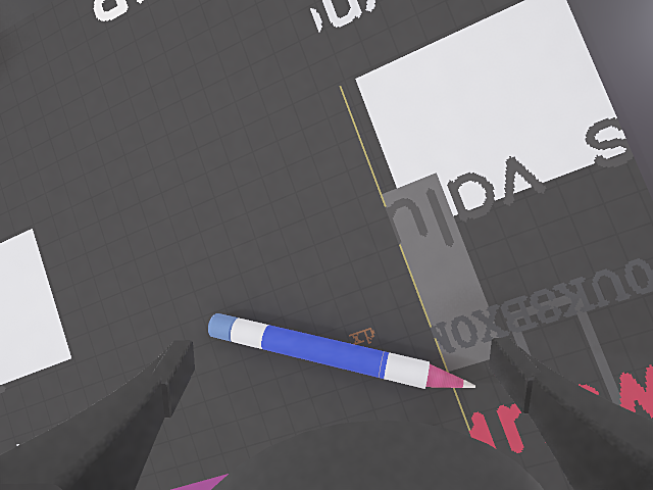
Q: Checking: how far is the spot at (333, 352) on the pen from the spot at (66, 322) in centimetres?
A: 14.1
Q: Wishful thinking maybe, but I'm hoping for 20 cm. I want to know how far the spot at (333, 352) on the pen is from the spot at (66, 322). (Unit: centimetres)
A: 14.1
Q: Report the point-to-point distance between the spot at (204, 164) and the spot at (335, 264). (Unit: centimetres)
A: 7.8
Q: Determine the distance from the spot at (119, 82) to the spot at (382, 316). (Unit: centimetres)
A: 17
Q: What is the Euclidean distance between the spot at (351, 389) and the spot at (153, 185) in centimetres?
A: 13.3
